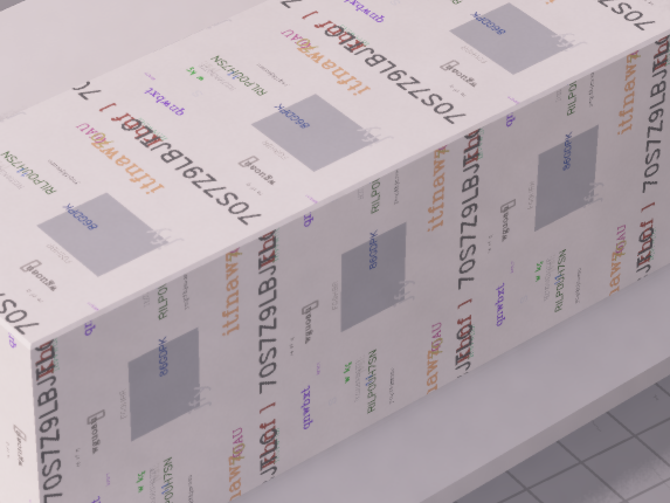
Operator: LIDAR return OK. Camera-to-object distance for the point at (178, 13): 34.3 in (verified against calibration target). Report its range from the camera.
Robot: The stated value is 34.3 in.
